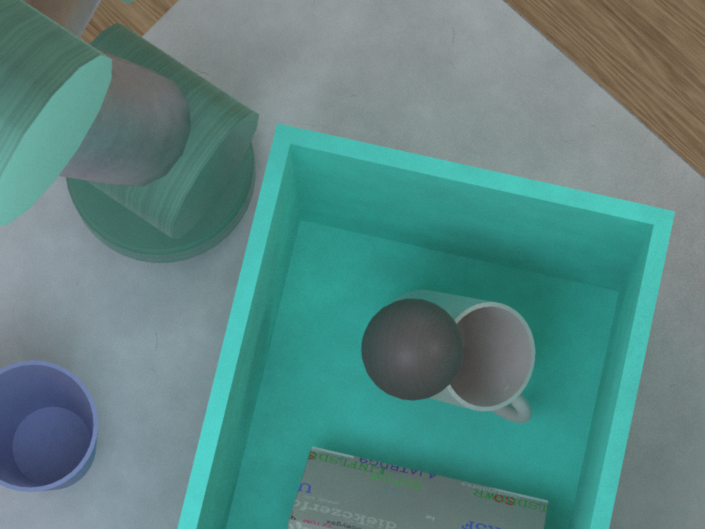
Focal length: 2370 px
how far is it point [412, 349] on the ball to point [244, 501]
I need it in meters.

Measured in 3D, the distance from point [412, 349] on the ball to point [244, 501] is 0.24 m.

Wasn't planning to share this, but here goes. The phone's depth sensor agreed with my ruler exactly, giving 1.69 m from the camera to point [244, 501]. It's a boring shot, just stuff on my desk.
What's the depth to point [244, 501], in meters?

The camera is separated from point [244, 501] by 1.69 m.

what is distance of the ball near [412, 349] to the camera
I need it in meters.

The camera sees the ball near [412, 349] at a depth of 1.52 m.

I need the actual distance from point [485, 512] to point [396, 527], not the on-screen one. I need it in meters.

The distance from point [485, 512] to point [396, 527] is 0.07 m.

